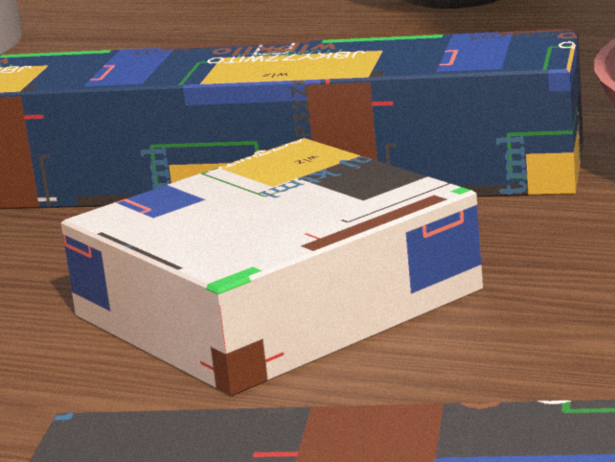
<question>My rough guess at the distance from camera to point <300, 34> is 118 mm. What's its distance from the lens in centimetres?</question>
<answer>Roughly 71.2 centimeters.</answer>
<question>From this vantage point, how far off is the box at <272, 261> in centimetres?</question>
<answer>Roughly 41.9 centimeters.</answer>
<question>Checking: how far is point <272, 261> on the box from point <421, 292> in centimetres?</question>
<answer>Roughly 4.6 centimeters.</answer>
